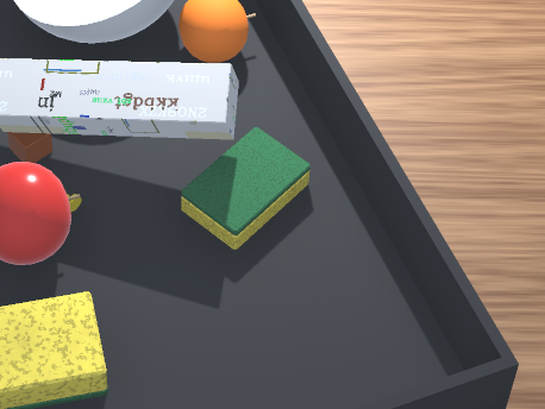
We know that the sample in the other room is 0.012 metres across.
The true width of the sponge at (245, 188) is 0.06 metres.
